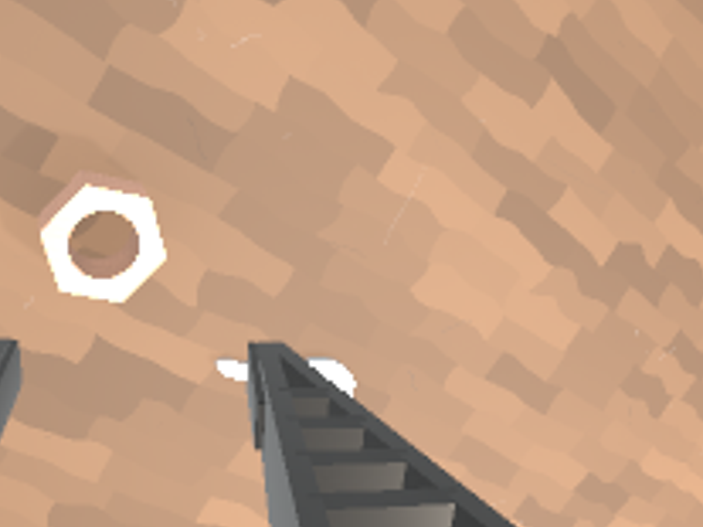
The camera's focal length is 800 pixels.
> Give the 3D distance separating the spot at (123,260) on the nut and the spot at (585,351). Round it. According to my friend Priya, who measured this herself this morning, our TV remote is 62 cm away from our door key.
Measured point to point, the spot at (123,260) on the nut and the spot at (585,351) are 20 cm apart.
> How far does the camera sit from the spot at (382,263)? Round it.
The distance between the lens and the spot at (382,263) is 27 cm.
